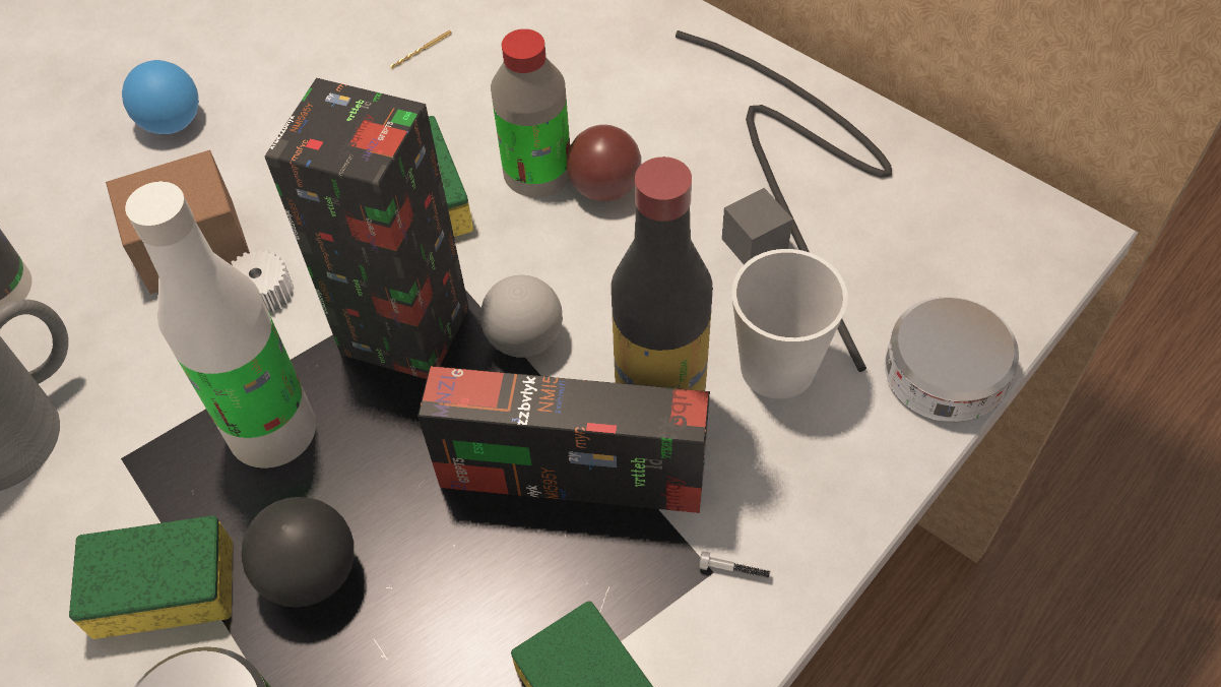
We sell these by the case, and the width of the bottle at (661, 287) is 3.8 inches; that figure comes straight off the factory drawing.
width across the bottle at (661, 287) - 3.8 inches
